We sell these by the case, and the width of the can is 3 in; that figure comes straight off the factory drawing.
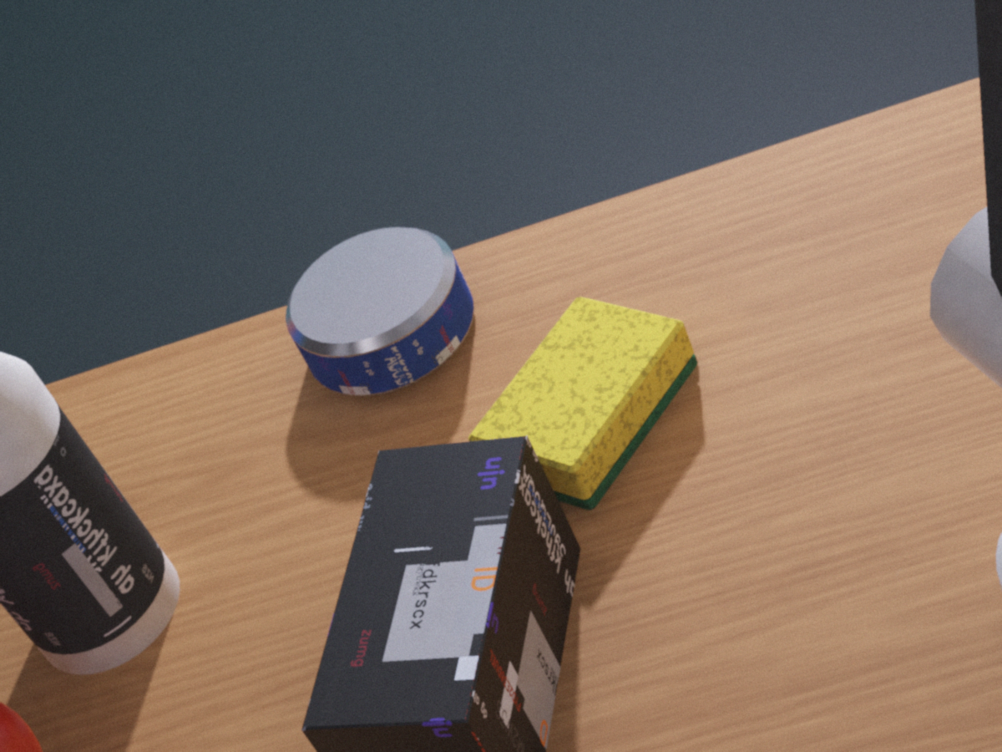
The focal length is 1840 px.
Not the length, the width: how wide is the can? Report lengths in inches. 3 in
